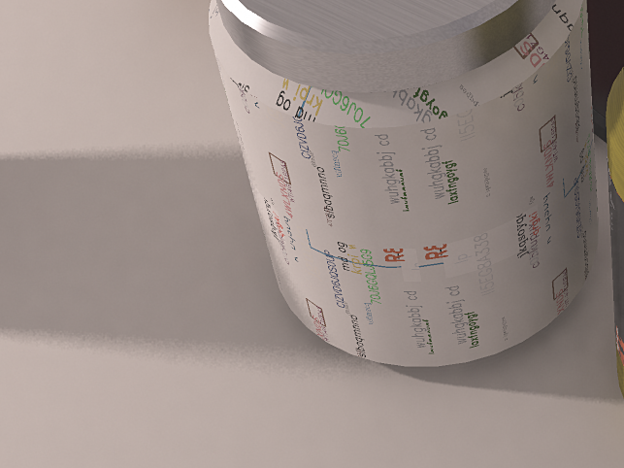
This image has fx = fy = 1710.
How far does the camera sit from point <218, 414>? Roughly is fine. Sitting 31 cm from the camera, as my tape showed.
According to the information above, 31 cm.

